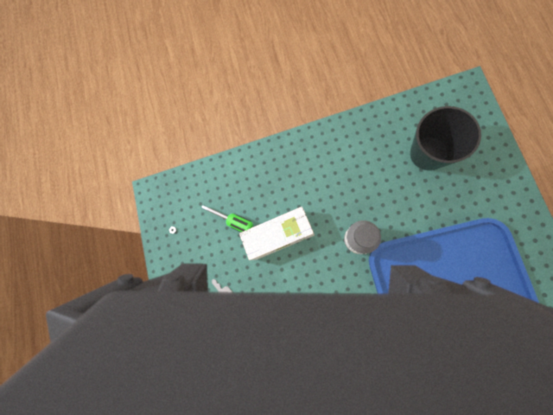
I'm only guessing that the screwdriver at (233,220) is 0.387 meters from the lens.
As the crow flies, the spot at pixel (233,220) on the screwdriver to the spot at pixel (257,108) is 0.838 meters.
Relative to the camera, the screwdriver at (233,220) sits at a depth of 0.474 meters.
